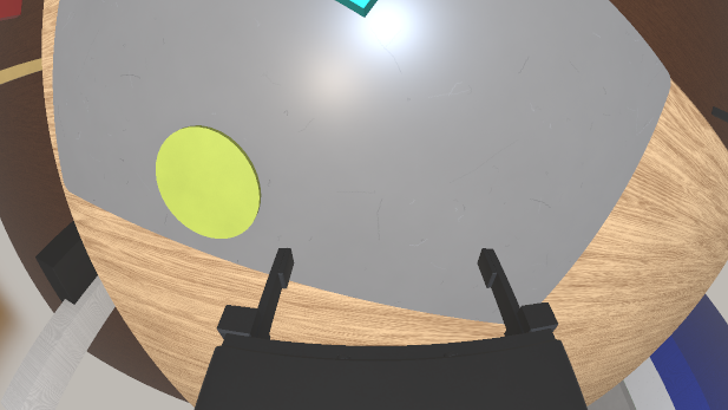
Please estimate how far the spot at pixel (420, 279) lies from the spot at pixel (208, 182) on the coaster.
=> roughly 19.6 centimeters
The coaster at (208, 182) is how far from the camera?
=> roughly 19.3 centimeters
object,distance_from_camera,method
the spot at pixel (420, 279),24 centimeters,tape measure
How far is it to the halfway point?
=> 12 centimeters
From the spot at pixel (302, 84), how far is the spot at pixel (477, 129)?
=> roughly 11.6 centimeters
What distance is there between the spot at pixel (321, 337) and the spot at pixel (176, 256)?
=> roughly 18 centimeters
